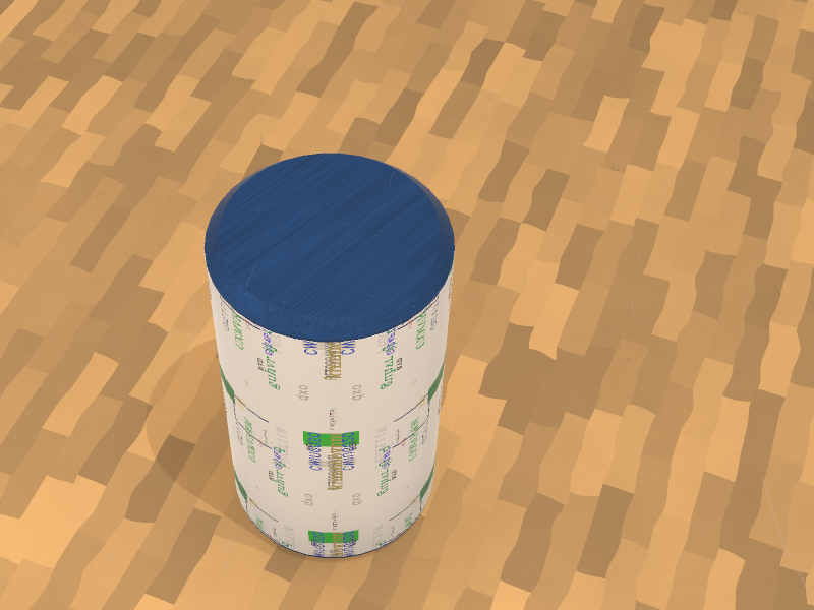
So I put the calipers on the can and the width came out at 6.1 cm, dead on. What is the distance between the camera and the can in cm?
31.5 cm.
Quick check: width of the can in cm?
Based on your figure, 6.1 cm.
